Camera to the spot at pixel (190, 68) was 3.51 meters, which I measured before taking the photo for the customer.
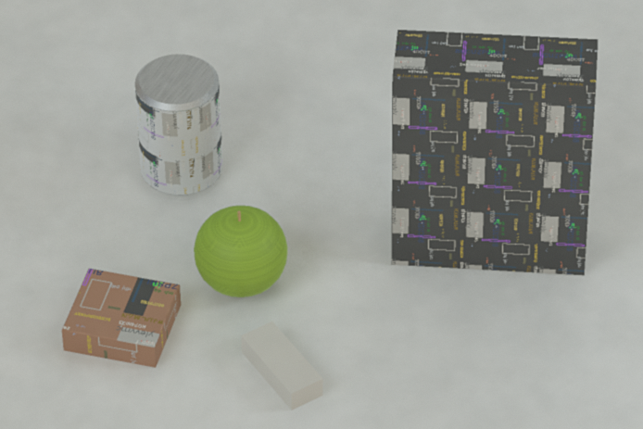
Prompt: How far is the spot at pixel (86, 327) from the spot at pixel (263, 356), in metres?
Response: approximately 0.18 meters

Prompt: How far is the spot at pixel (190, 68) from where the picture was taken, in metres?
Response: 3.51 meters

